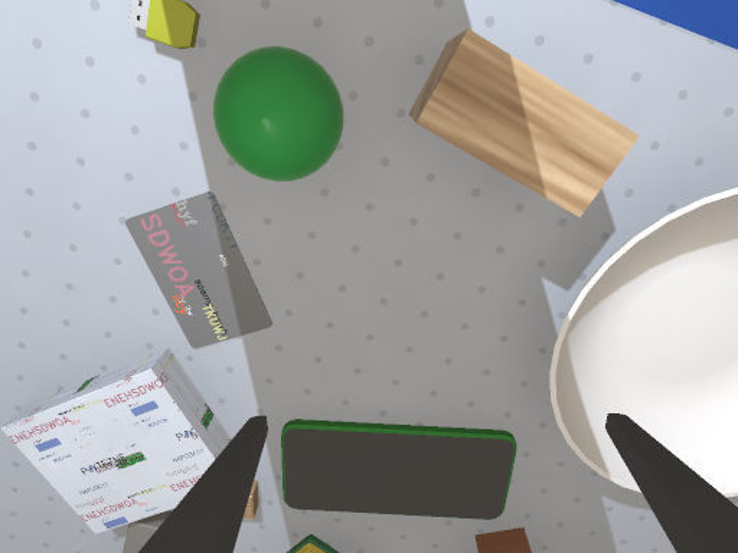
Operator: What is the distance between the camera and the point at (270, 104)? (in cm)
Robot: approximately 18.2 centimeters
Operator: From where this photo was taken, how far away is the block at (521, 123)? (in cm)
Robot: approximately 18.1 centimeters
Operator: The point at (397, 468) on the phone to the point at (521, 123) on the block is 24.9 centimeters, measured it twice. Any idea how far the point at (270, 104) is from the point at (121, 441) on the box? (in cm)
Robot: approximately 24.5 centimeters
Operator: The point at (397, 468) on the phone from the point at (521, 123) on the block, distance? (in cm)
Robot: 24.9 centimeters
